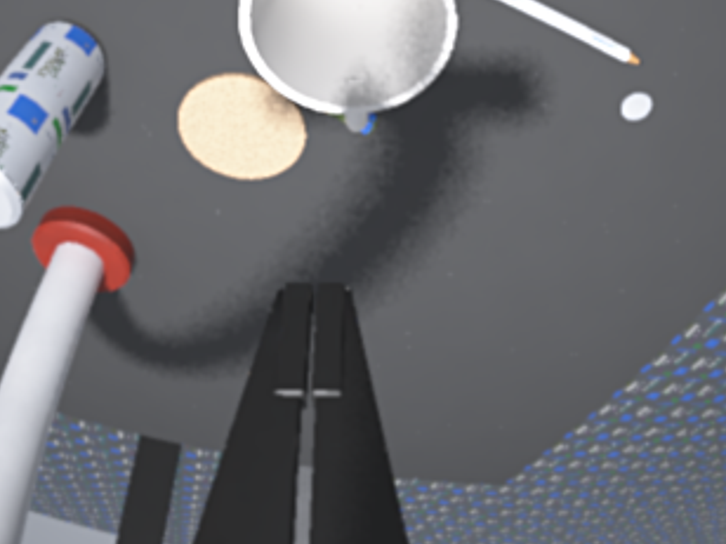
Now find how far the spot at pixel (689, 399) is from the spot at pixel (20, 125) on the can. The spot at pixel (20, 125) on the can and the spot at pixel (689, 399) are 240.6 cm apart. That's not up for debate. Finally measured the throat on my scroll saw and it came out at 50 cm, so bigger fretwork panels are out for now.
240.6 cm
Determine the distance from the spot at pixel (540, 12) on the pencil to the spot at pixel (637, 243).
24.6 cm
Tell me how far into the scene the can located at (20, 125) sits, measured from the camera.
28.5 cm
